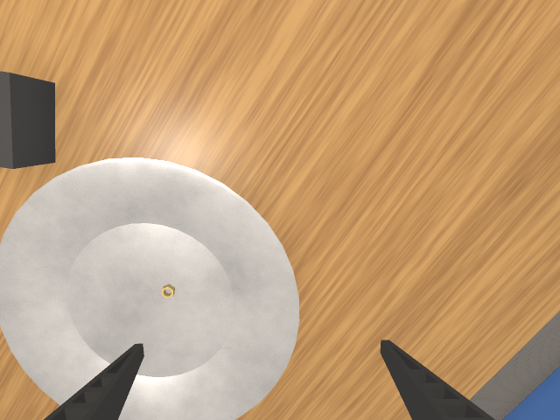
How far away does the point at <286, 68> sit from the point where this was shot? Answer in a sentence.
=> Its depth is about 23.8 centimeters.
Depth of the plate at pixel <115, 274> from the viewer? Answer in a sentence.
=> I'd estimate 26.4 centimeters.
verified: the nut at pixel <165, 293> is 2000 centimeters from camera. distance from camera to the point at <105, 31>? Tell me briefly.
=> Depth: 22.5 centimeters.
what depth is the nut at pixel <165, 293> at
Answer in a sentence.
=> Roughly 26.8 centimeters. The 2000 centimeters figure must have the wrong number or unit.
